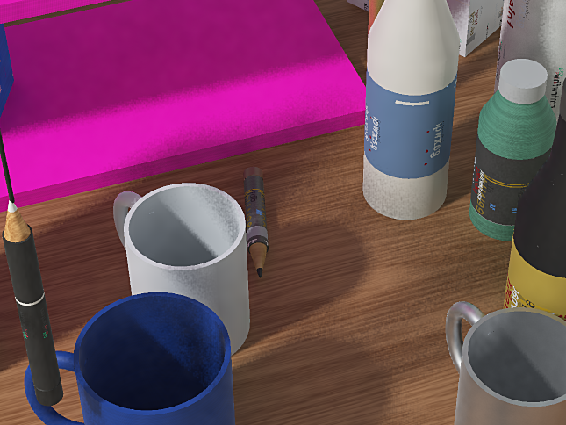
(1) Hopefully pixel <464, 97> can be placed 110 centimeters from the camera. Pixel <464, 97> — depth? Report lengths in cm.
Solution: about 110.1 centimeters
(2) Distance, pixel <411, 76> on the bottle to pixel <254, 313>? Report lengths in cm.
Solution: about 18.7 centimeters
